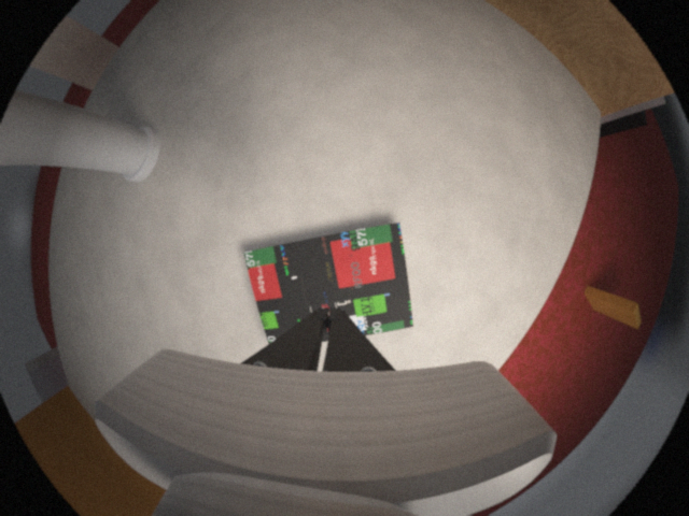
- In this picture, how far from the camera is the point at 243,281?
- approx. 10.2 inches
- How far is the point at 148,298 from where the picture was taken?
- approx. 10.6 inches
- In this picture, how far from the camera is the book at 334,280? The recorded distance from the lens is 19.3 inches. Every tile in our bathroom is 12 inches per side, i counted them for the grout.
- 19.3 inches
